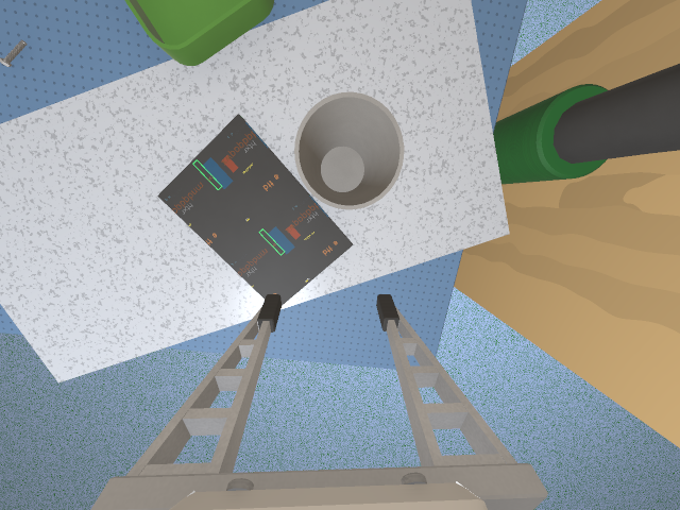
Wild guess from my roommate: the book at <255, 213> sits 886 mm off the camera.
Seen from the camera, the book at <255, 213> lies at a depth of 262 mm.
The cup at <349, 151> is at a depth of 256 mm.
